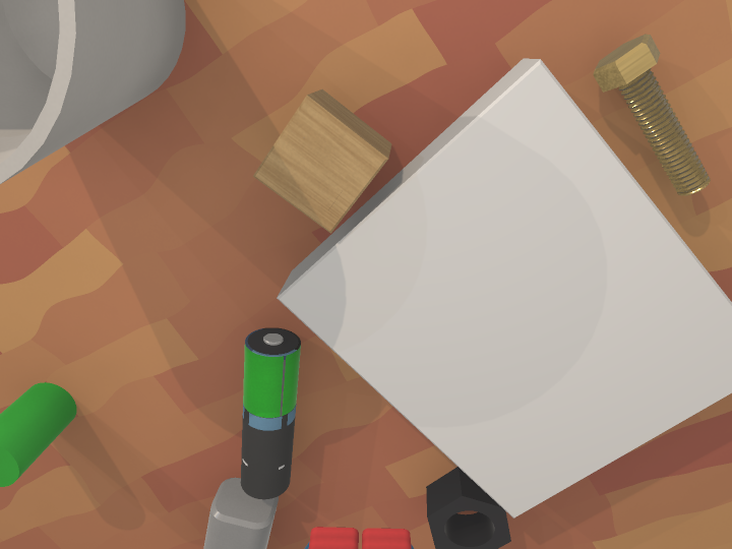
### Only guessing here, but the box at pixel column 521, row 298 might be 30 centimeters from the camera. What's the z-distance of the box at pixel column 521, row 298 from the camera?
16.7 centimeters

